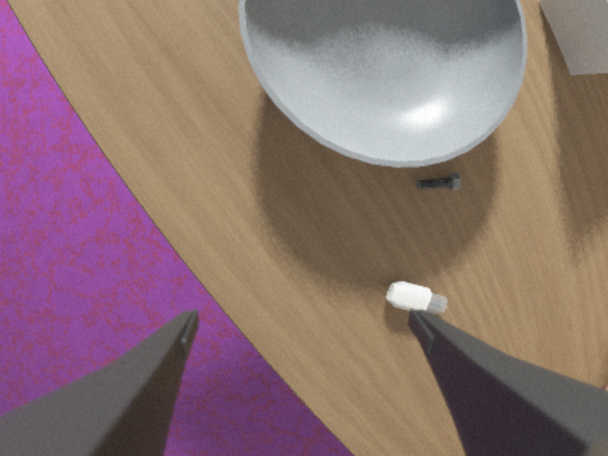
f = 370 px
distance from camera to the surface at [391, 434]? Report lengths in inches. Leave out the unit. 11
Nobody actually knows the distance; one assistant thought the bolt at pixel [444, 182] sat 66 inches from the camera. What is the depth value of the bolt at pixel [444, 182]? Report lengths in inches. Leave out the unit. 8.4
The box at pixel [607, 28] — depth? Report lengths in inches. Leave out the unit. 5.7
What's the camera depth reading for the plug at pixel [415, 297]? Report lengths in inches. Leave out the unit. 8.9
